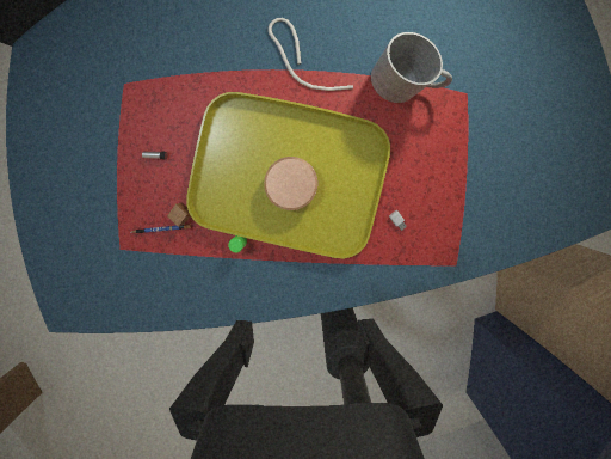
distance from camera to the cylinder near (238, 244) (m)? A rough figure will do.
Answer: 0.45
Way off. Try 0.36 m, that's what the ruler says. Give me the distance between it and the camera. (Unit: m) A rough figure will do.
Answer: 0.36
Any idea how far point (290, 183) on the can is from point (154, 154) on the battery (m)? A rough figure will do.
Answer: 0.2
